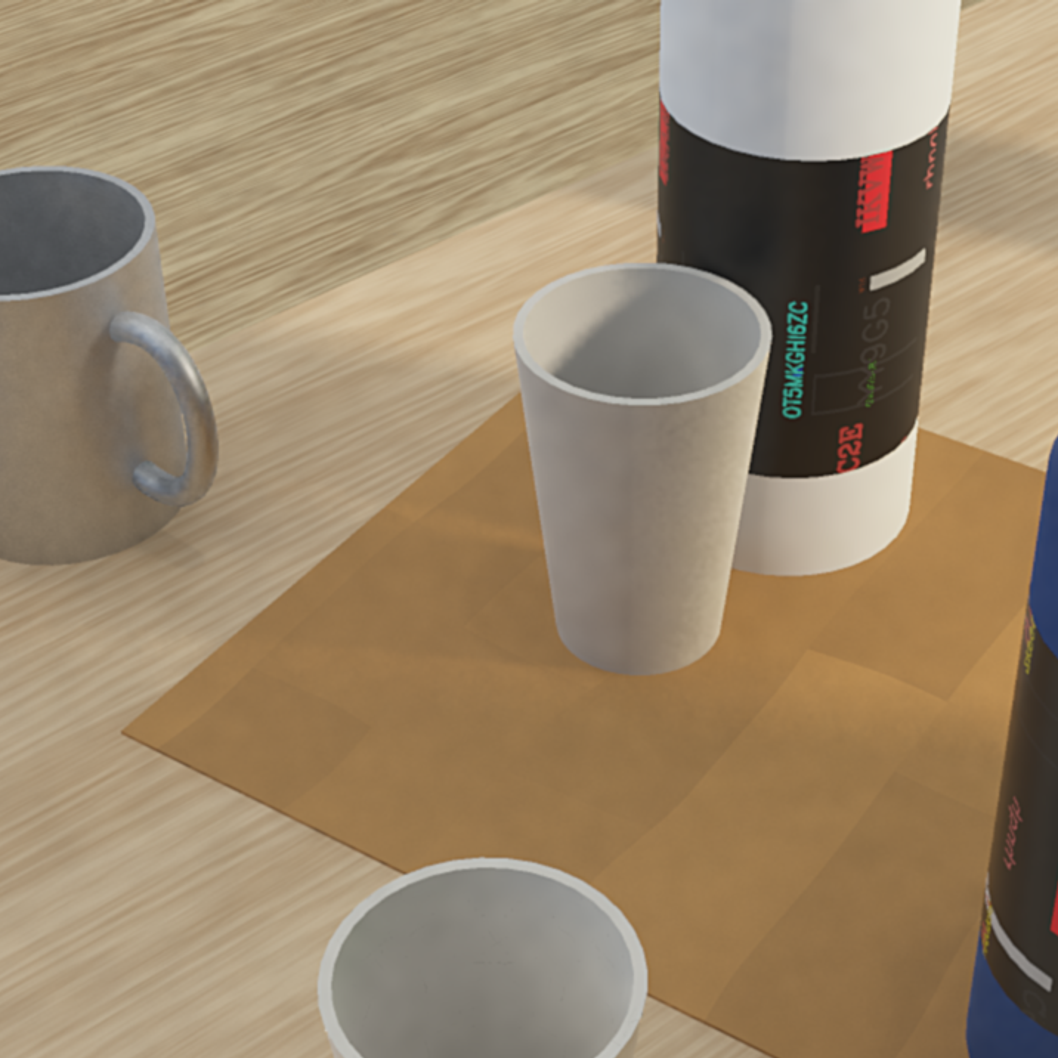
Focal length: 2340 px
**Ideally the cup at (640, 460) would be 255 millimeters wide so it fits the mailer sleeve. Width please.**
65 millimeters

